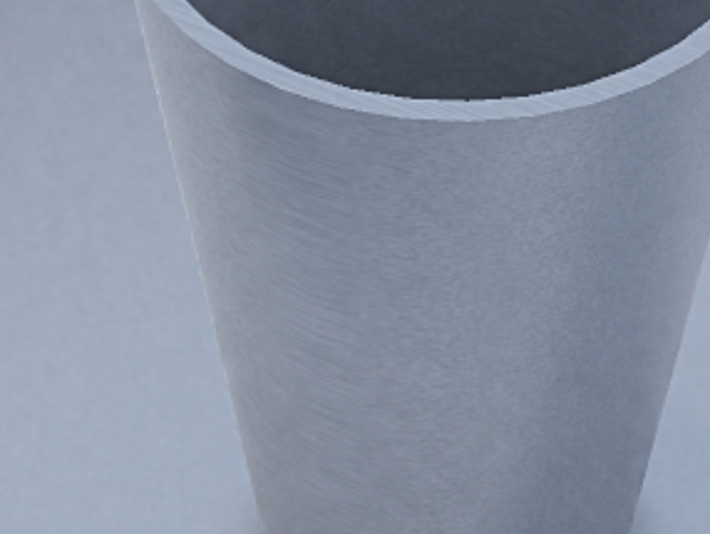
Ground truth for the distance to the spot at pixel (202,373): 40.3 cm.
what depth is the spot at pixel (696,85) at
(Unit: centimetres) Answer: 28.8 cm
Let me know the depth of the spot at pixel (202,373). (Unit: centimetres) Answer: 40.3 cm
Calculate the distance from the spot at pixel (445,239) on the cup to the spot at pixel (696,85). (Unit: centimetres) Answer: 3.2 cm
